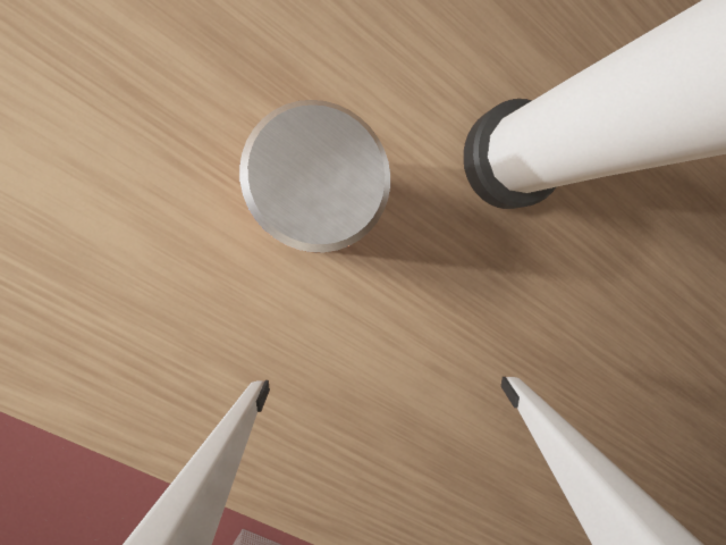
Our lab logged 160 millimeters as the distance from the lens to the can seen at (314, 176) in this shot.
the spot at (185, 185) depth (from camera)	248 millimeters.
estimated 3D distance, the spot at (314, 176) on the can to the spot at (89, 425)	256 millimeters.
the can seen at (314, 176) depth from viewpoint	160 millimeters.
